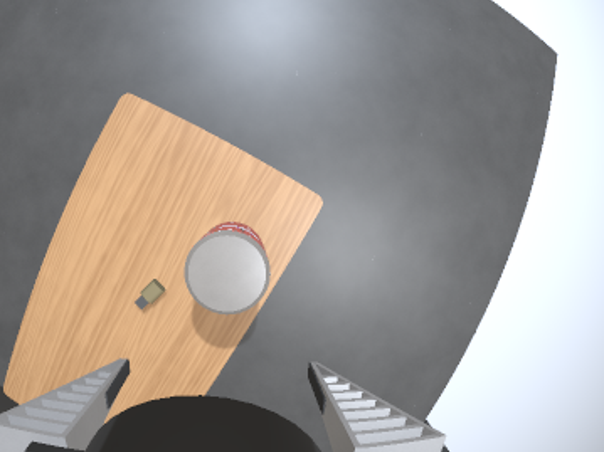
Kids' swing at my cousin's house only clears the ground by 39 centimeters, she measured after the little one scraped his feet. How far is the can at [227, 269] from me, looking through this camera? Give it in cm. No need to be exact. 30 centimeters
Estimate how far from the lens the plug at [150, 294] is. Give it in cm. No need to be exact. 38 centimeters
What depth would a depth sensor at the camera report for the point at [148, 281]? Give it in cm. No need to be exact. 39 centimeters
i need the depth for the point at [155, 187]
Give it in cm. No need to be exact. 38 centimeters
